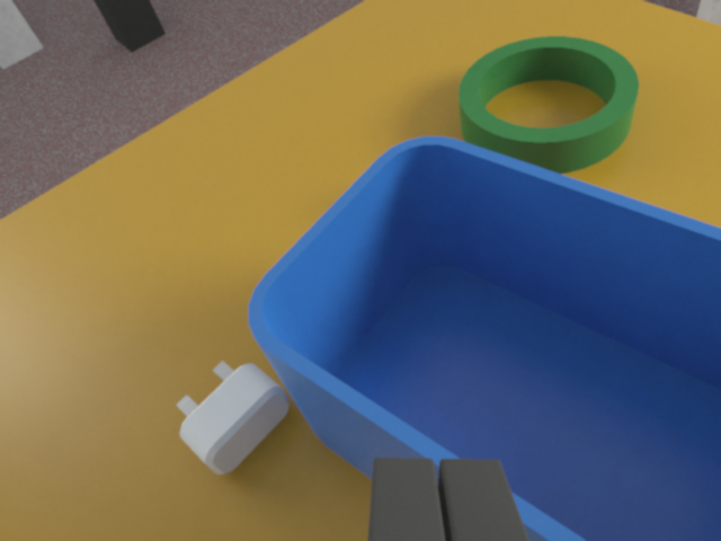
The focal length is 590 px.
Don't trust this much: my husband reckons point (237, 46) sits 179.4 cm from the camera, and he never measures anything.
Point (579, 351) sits 25.9 cm from the camera.
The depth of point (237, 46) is 187.3 cm.
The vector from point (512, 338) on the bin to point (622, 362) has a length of 4.7 cm.
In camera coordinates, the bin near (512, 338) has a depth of 26.9 cm.
